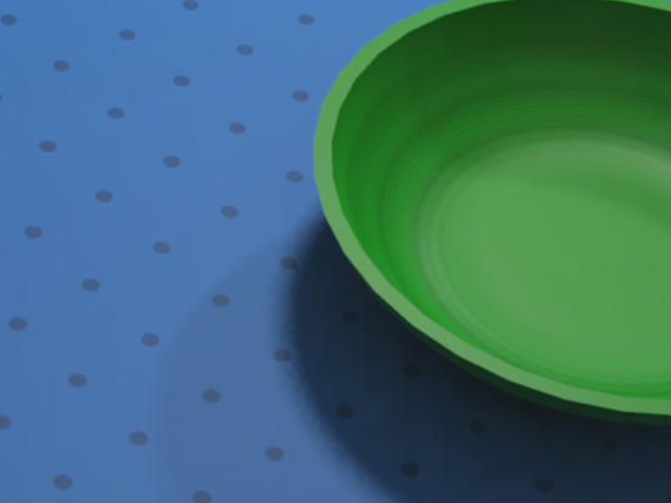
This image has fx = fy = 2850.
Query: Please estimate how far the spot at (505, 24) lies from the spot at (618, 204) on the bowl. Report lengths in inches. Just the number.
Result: 1.5
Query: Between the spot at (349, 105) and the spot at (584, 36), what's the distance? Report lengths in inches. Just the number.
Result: 2
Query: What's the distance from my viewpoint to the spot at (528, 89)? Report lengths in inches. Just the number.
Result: 19.6
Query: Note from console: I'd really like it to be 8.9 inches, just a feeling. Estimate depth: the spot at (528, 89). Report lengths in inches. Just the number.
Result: 19.6
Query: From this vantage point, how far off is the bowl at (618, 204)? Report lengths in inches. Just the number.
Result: 19.2
